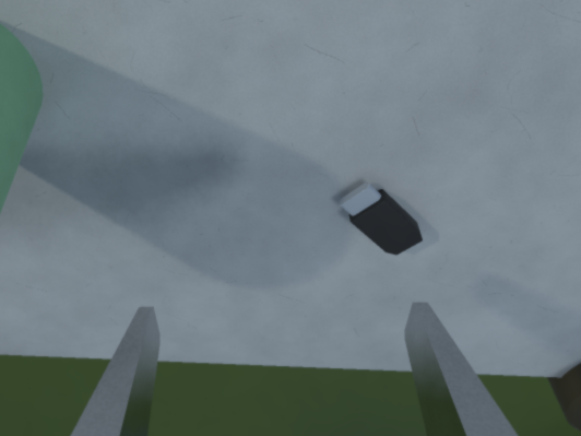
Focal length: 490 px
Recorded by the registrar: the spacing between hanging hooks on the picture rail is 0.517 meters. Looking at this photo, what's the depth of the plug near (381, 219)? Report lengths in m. About 0.238 meters from the camera.
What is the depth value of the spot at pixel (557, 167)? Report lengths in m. The depth is 0.232 meters.
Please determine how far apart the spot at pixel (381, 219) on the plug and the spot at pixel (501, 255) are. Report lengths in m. Around 0.079 meters, point to point.
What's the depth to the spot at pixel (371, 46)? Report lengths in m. Roughly 0.189 meters.
